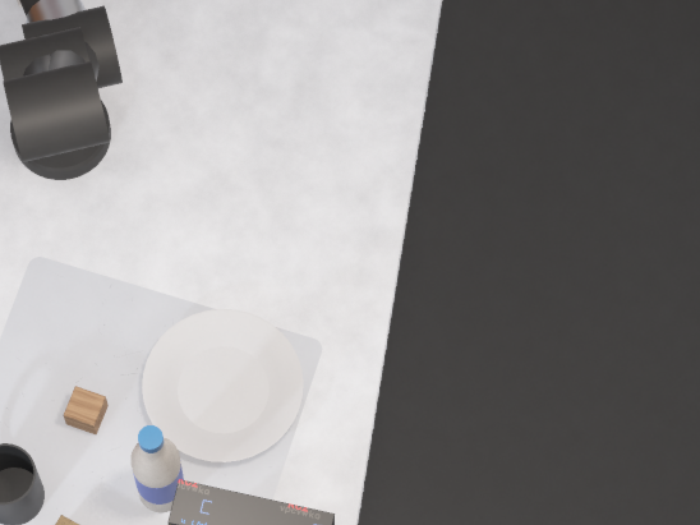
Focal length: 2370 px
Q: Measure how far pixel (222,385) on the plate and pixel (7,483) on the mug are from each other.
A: ~0.3 m
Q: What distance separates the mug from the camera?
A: ~3.02 m
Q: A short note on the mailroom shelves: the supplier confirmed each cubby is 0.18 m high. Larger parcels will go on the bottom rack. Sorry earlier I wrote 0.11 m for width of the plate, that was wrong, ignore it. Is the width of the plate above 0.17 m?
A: Yes
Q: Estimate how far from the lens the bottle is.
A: ~2.86 m
